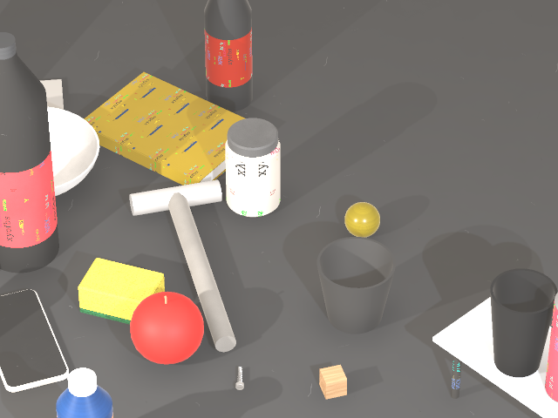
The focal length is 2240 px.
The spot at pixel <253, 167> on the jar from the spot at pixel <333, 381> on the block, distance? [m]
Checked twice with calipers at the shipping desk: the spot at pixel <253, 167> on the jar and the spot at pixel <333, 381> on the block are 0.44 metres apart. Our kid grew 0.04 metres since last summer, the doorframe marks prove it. Straight line: 0.44 metres.
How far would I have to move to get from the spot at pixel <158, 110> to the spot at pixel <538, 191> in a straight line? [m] 0.68 metres
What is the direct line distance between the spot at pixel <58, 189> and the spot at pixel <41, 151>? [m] Straight line: 0.22 metres.
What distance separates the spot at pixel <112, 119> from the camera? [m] The depth is 3.93 metres.
